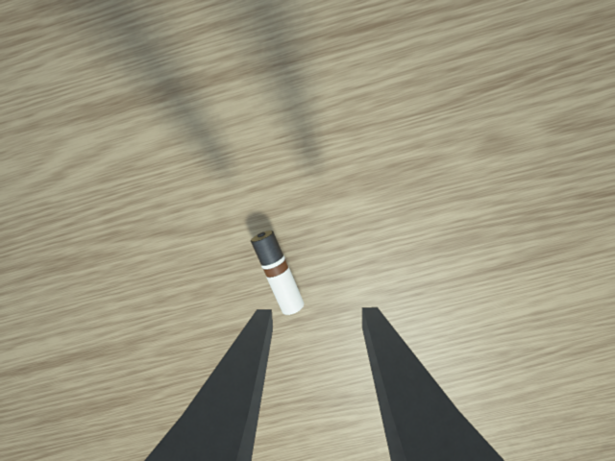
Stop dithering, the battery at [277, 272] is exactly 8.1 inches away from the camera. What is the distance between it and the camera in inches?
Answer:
8.1 inches
